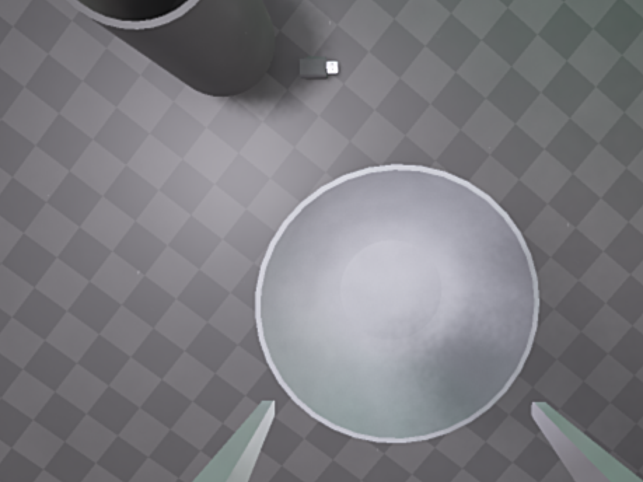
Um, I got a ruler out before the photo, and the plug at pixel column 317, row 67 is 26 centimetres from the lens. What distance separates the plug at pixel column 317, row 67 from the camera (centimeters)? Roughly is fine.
The depth is 26 centimetres.

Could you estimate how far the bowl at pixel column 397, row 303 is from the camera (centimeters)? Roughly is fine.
28 centimetres from the camera.

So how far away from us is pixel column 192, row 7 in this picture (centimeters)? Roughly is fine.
The camera is 17 centimetres from pixel column 192, row 7.

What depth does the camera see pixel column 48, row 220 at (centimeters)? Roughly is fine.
The camera is 30 centimetres from pixel column 48, row 220.

